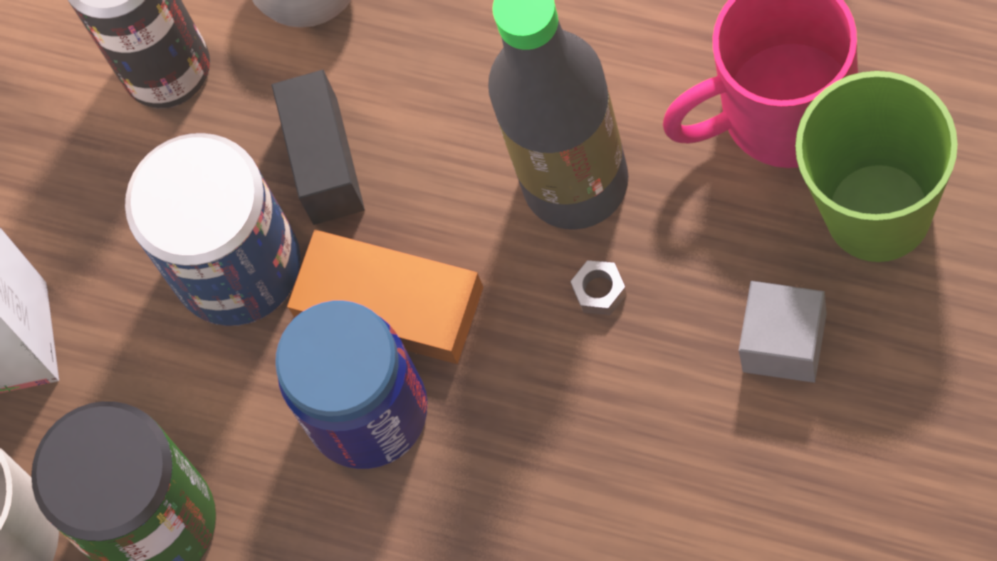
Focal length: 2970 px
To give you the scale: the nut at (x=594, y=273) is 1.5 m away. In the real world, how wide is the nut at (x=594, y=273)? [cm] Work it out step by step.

Distance = 150.0 cm (as stated)
Endpoints: (577, 297), (620, 278)
Apparent size = sqrt((620 - 577)**2 + (297 - 278)**2) = 47 px
Physical size = distance * apparent size / focal length = 150.0 * 47 / 2970 = 2.4 cm
